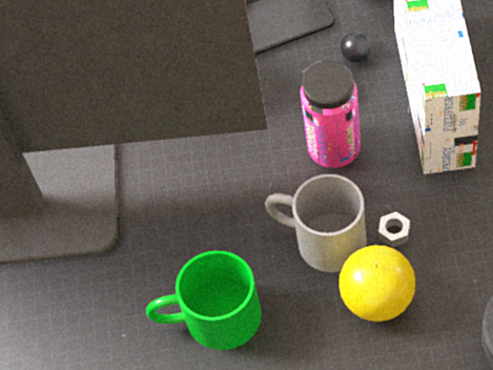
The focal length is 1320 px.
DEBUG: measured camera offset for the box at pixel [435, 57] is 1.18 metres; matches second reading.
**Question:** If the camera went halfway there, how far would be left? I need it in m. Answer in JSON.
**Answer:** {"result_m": 0.59}

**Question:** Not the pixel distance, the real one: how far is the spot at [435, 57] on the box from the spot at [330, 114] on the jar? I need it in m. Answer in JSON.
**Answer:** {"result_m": 0.11}

